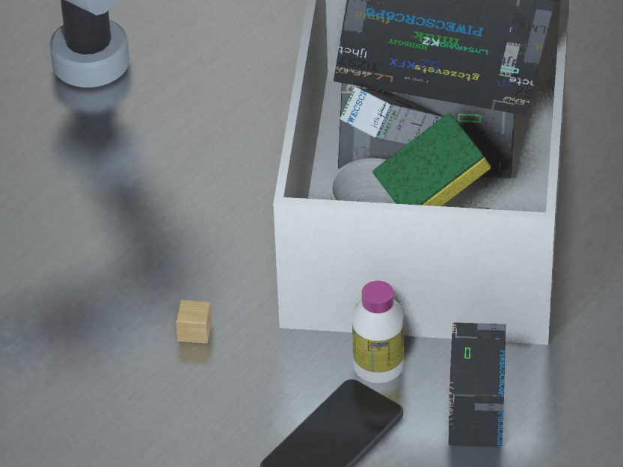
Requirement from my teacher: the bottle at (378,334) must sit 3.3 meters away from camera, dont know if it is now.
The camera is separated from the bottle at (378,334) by 2.6 meters.
